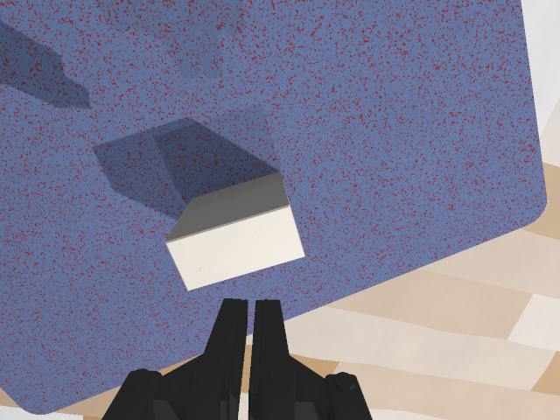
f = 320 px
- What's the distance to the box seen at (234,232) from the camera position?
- 161 mm.
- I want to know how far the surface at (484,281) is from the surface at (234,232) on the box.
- 227 mm.
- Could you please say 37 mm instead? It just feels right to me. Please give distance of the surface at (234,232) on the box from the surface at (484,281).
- 227 mm.
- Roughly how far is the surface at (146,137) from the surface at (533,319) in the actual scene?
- 354 mm.
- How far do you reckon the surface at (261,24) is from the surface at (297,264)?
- 168 mm.
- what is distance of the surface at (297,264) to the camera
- 254 mm.
